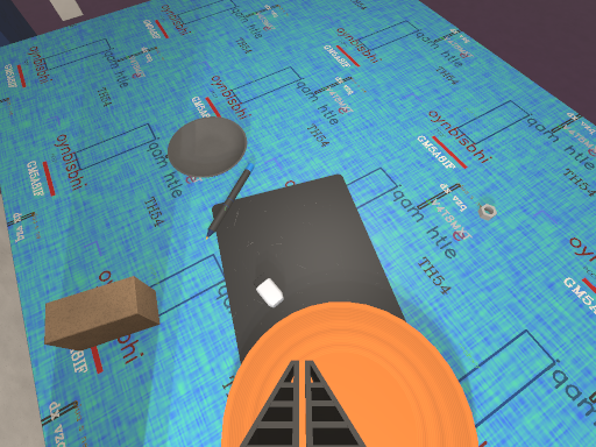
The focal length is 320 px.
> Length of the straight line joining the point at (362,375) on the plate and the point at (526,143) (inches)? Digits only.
17.7
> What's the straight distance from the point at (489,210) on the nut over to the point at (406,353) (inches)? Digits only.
9.6
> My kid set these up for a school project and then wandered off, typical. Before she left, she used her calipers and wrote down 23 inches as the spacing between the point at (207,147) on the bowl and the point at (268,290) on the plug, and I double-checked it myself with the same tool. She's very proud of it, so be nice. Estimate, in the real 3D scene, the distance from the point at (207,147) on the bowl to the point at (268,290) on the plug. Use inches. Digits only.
23
